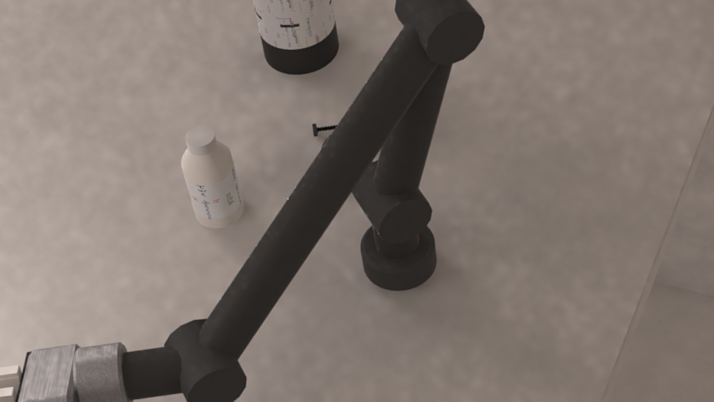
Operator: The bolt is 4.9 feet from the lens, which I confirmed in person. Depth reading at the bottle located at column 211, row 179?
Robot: About 4.5 feet.
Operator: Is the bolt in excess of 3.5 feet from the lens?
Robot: Yes.
